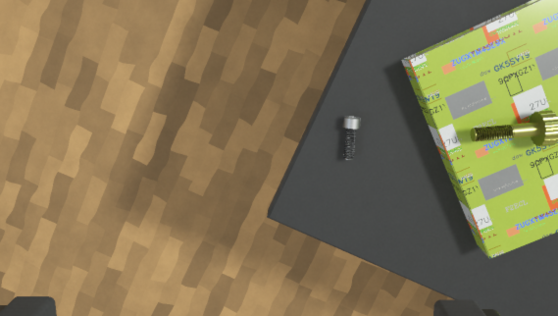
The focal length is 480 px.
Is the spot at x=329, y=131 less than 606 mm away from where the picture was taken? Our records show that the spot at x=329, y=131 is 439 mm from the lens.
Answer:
yes
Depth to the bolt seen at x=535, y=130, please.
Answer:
385 mm
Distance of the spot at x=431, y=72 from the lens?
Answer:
397 mm
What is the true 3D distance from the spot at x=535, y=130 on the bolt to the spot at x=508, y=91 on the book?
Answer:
39 mm
